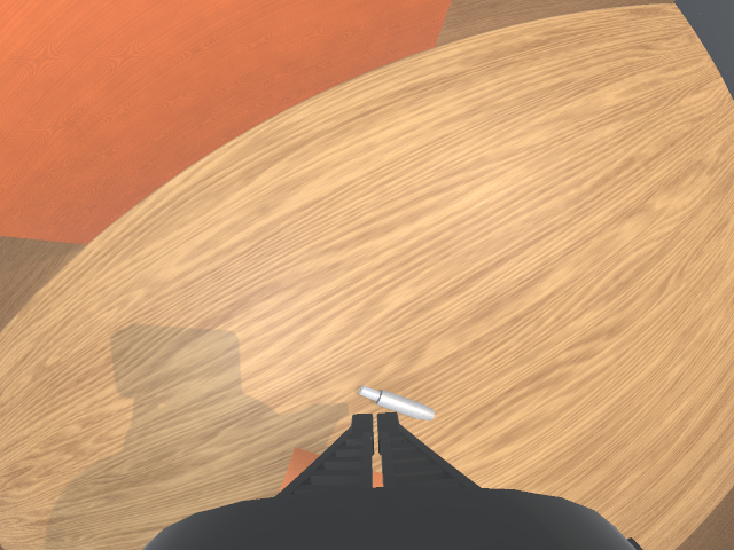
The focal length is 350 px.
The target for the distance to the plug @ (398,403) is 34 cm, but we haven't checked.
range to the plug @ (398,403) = 17 cm
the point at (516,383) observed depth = 18 cm
